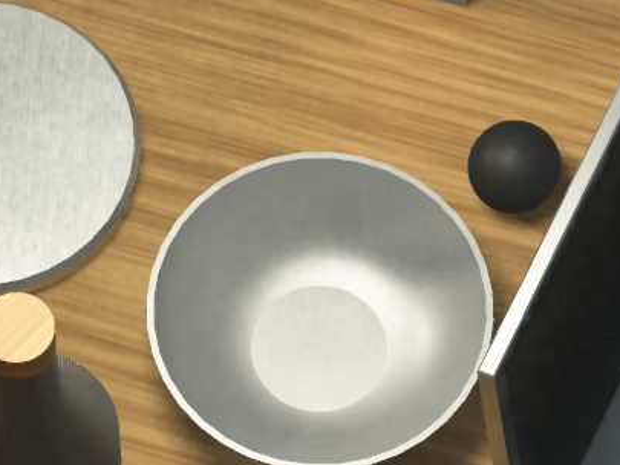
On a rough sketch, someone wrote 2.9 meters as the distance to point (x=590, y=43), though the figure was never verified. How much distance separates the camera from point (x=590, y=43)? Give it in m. 2.7 meters
